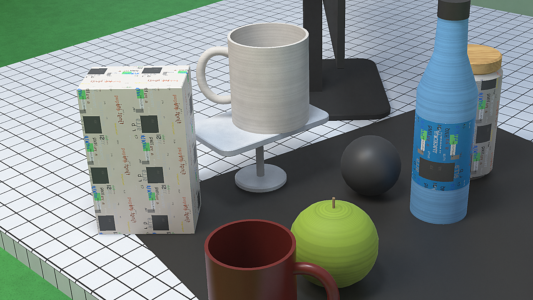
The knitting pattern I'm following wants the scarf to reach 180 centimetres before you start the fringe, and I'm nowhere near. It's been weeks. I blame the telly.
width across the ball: 6.5 centimetres
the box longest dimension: 17.3 centimetres
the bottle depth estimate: 75.2 centimetres
